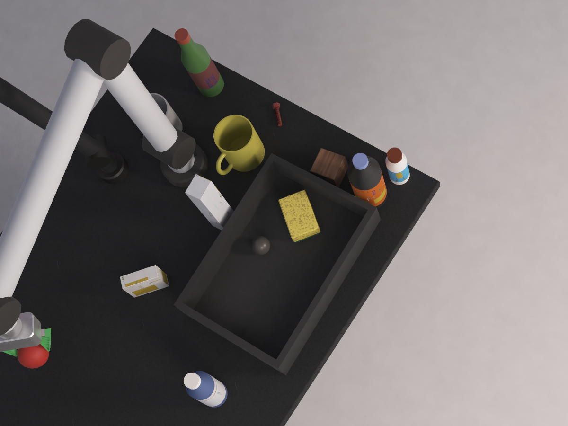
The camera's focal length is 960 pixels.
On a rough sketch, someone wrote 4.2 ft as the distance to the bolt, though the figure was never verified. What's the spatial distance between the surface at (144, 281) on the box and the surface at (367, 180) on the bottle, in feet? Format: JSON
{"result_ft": 1.7}
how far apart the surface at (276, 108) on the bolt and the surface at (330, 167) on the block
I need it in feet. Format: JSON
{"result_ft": 0.7}
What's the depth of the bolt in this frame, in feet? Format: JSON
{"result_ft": 7}
